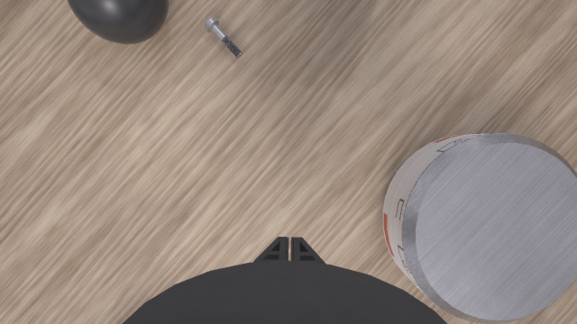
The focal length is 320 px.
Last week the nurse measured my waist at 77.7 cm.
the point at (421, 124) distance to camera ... 16.8 cm
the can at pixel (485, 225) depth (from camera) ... 13.6 cm
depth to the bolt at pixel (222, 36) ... 15.5 cm
